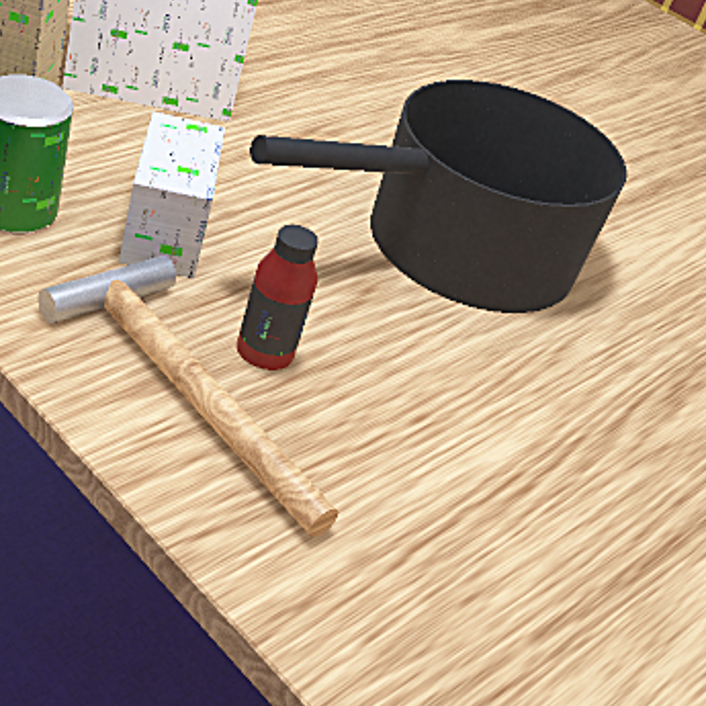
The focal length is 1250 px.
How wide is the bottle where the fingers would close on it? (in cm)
4 cm

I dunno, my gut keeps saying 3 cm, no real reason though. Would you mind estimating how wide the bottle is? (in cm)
4 cm

